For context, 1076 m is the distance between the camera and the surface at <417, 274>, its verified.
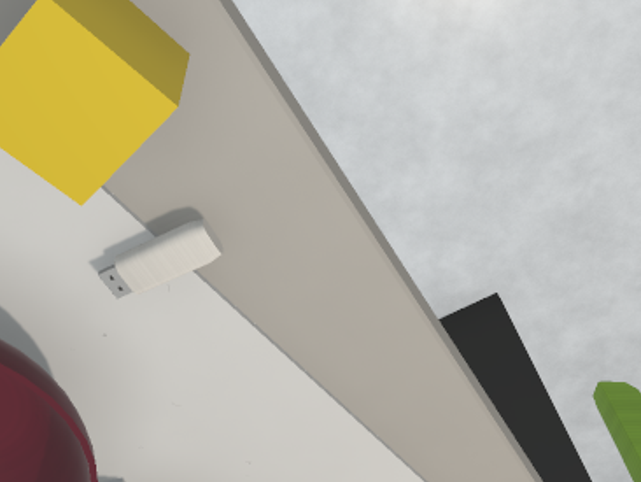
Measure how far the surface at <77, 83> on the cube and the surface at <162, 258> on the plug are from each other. About 93 mm, straight-line.
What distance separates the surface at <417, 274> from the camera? Roughly 1076 mm. The 1076 m figure must have the wrong number or unit.
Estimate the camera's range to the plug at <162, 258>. It's about 261 mm away.
